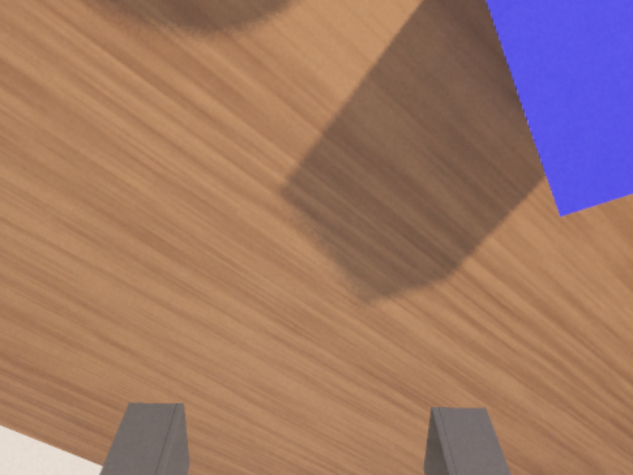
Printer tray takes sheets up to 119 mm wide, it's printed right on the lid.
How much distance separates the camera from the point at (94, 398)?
446 mm.
